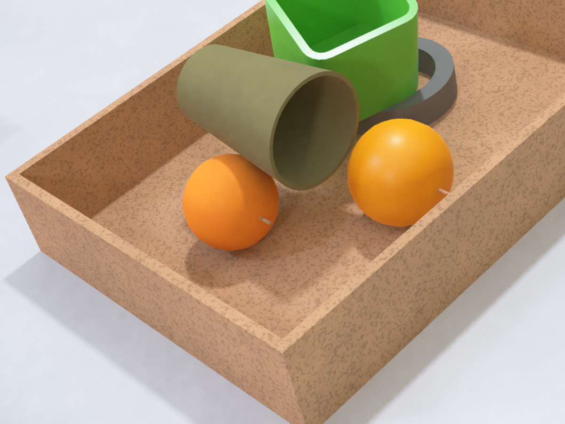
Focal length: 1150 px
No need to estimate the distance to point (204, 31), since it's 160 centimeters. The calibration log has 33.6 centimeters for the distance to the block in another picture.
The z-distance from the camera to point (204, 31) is 160 centimeters.
